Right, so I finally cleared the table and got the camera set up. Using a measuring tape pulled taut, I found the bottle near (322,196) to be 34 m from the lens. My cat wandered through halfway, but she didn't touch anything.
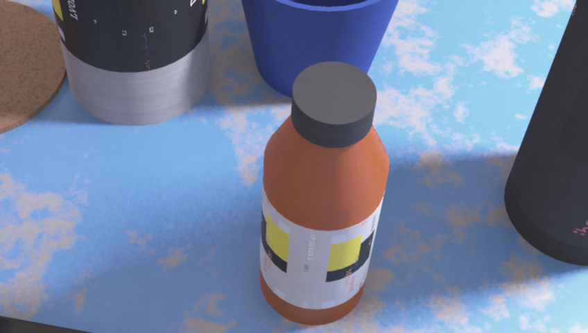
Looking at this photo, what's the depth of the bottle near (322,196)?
That 34 m doesn't fit this picture. I'd estimate 33.5 cm.
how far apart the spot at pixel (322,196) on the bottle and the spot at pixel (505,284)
13.4 cm or so.
